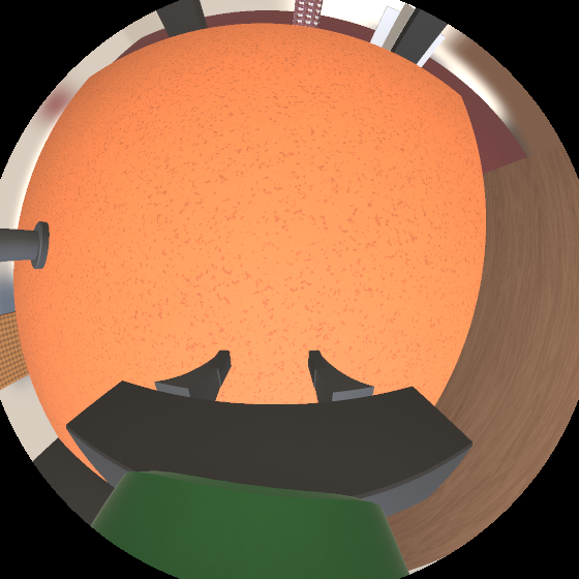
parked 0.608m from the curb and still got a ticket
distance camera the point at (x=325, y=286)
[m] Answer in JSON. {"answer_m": 0.163}
